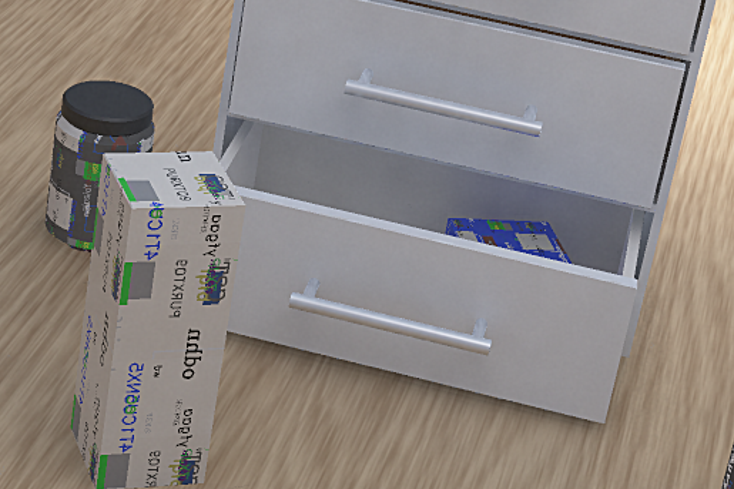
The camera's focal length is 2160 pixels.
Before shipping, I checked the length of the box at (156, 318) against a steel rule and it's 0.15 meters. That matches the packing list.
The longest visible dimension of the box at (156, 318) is 0.15 meters.
